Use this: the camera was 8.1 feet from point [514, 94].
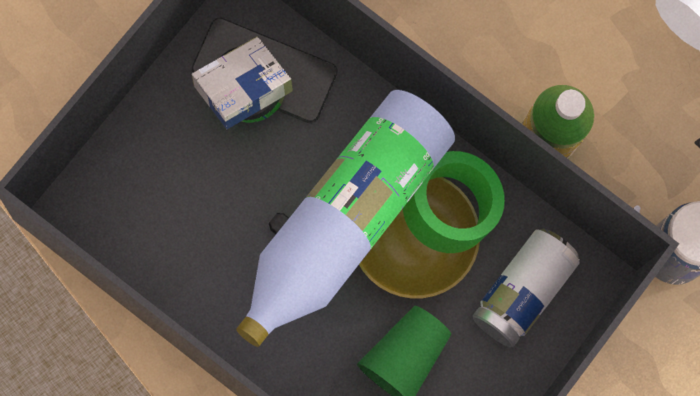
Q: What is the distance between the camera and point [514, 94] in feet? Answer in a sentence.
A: Point [514, 94] sits 8.1 feet from the camera.
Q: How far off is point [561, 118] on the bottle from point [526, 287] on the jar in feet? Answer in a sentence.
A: The straight-line distance between point [526, 287] on the jar and point [561, 118] on the bottle is 0.7 feet.
